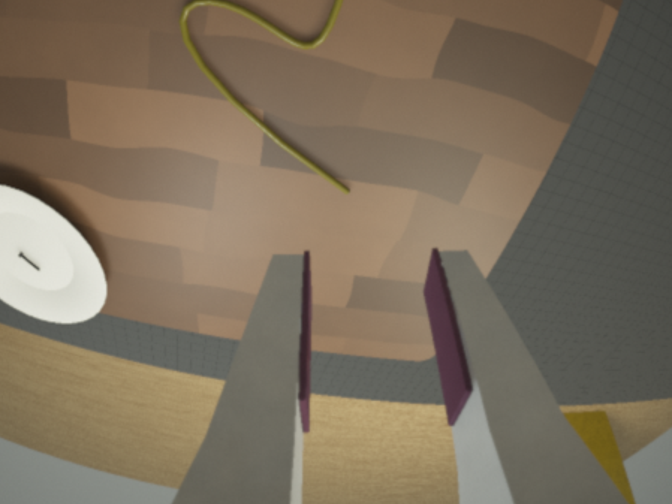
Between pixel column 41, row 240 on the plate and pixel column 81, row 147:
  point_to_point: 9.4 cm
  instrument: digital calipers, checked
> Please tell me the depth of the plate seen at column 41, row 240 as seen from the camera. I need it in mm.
270 mm.
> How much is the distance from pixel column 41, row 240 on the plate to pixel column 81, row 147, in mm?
94 mm.
